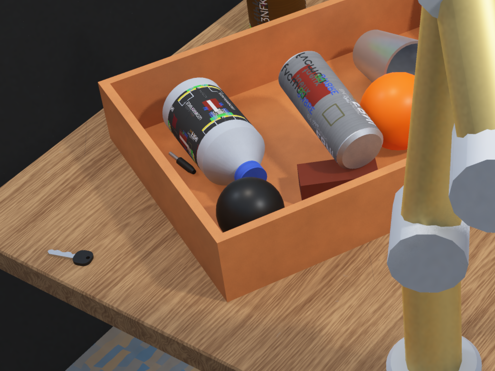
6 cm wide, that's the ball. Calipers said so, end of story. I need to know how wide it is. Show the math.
Physical span = 6.0 cm (from the question)
Answer: 6.0 cm
